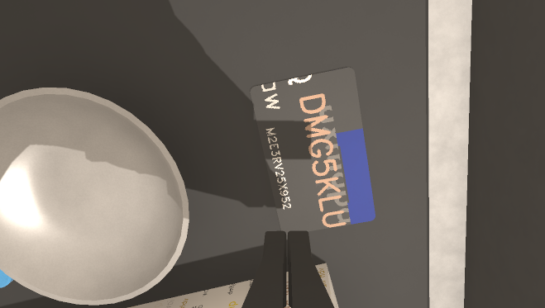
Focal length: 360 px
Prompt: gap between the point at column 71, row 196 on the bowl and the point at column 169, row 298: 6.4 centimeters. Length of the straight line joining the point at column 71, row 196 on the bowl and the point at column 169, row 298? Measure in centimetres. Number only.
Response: 6.4

